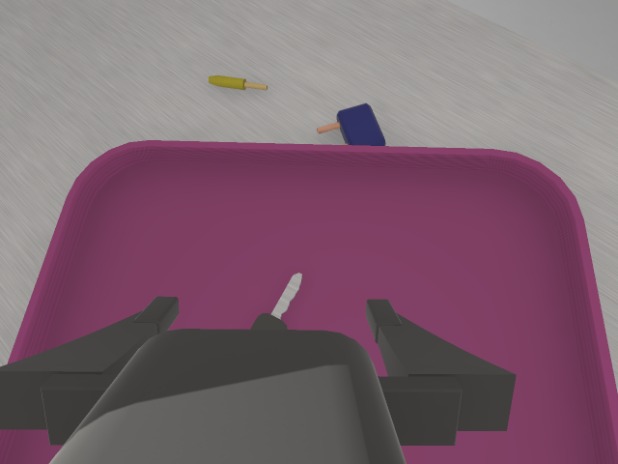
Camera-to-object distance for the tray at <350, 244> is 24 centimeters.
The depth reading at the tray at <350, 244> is 24 centimeters.
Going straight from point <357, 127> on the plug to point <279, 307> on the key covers 13.2 centimeters.
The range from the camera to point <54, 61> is 32.7 centimeters.
